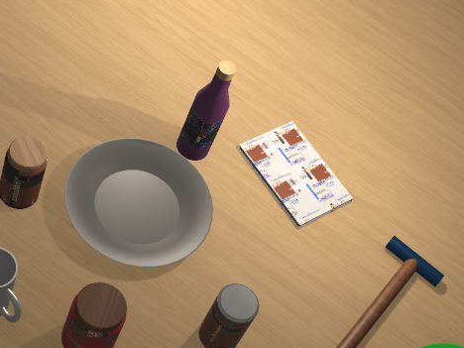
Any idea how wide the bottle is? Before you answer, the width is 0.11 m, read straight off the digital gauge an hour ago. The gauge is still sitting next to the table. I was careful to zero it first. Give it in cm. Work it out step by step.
Real size ≈ 11.0 cm (given)
There's nothing to calculate: the width is 11.0 cm.
